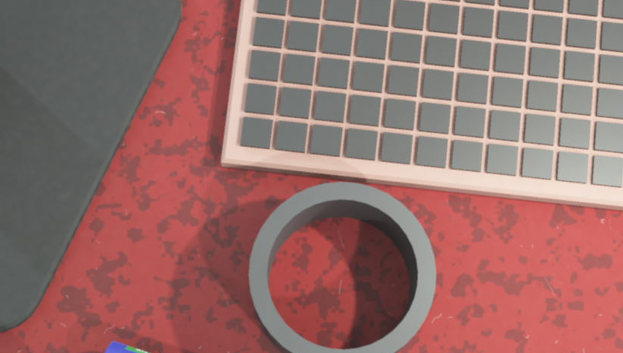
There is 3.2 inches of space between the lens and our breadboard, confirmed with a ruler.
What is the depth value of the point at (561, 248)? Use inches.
28.3 inches.
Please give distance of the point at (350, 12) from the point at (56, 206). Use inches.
7.5 inches.
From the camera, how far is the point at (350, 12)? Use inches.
28.6 inches.
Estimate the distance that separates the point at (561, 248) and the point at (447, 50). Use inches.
4.9 inches.
